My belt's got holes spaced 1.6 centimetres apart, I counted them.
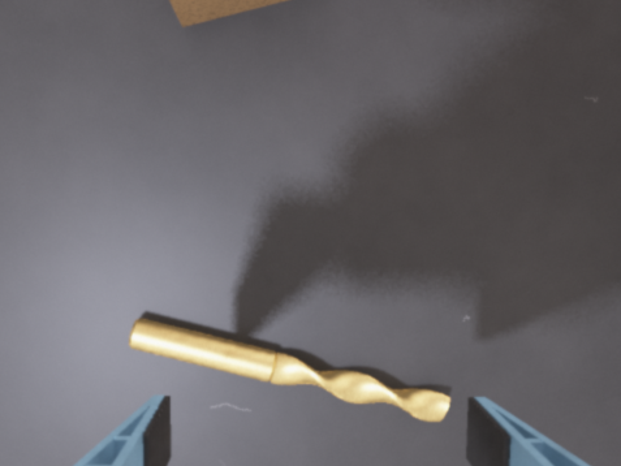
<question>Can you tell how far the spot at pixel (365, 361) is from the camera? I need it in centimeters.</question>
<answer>~22.5 centimetres</answer>
